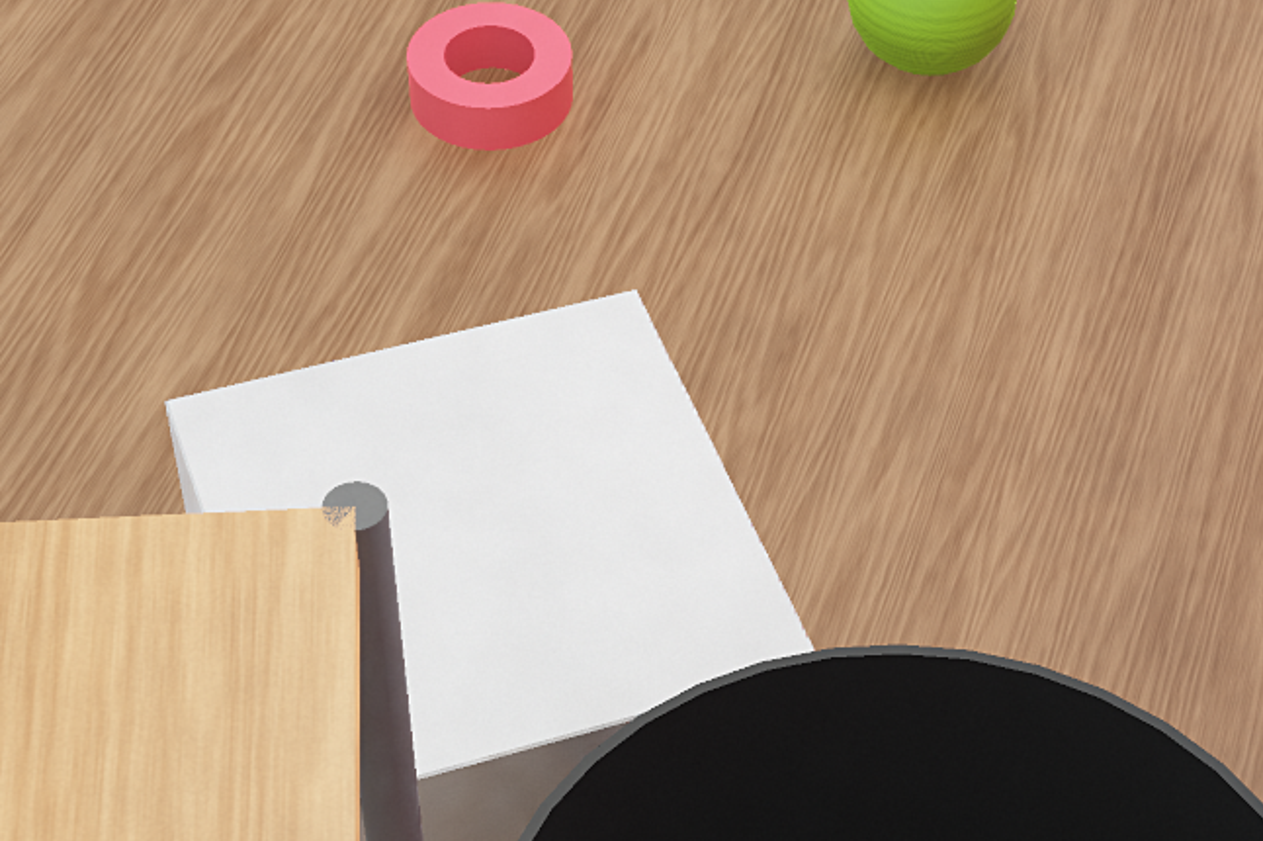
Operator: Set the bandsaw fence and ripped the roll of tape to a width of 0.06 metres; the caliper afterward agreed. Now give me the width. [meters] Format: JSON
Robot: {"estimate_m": 0.06}
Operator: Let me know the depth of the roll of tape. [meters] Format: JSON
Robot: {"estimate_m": 1.06}
